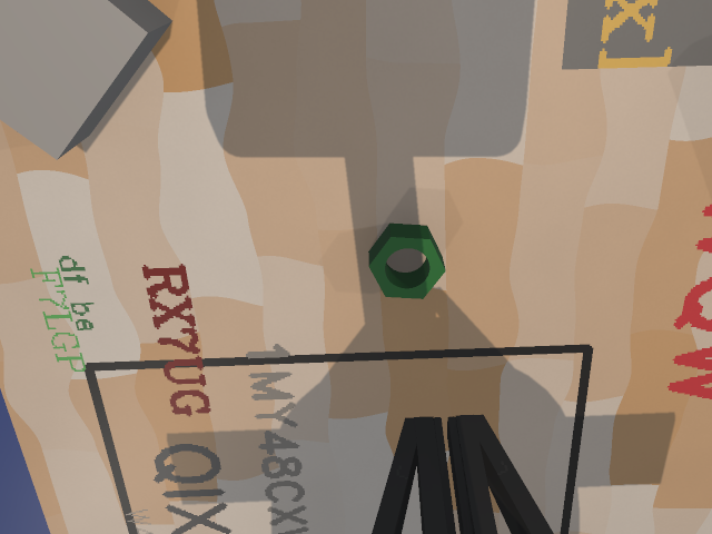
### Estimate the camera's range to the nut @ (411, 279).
7.9 inches

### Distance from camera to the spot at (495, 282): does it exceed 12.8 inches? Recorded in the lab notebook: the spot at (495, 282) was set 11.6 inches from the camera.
No

